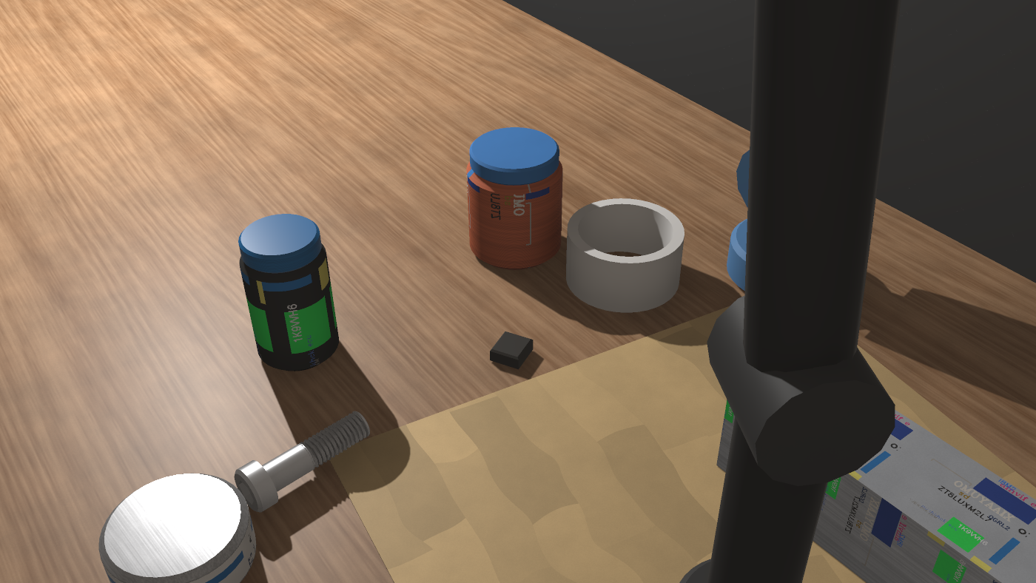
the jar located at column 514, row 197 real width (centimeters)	7.6
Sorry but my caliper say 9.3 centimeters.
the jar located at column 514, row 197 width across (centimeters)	9.3
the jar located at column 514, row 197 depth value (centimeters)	97.9
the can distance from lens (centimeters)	71.6
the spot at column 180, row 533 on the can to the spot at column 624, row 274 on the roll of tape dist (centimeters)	45.4
